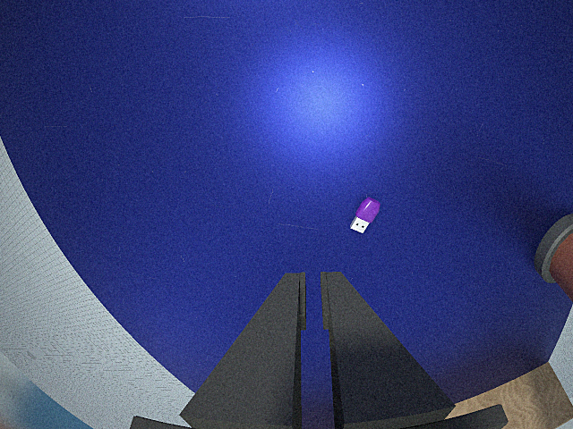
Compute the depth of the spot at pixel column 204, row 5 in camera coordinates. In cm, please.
16.5
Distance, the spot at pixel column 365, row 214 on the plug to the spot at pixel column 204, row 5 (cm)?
20.3
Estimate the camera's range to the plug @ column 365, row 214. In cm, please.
22.4
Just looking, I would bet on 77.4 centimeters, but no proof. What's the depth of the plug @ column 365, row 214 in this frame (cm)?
22.4
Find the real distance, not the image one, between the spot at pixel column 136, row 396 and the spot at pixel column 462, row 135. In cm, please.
259.2
